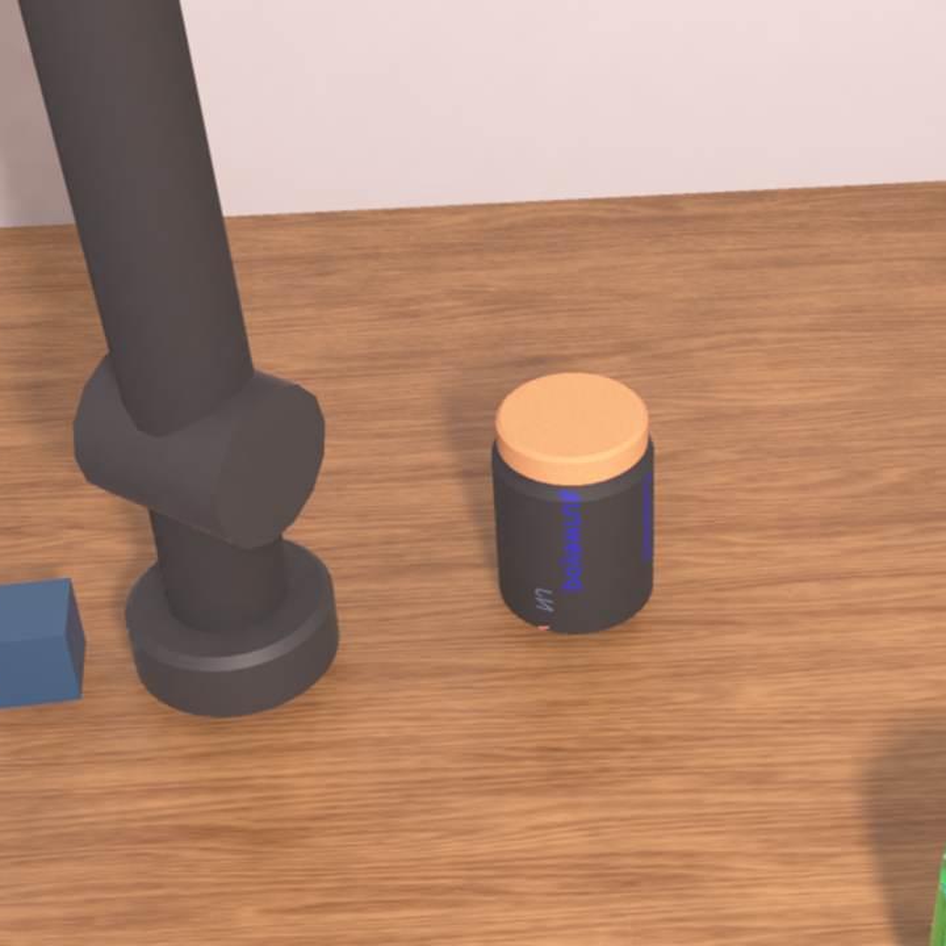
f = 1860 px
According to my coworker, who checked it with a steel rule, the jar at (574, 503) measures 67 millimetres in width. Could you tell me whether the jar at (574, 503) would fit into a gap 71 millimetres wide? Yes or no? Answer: Yes
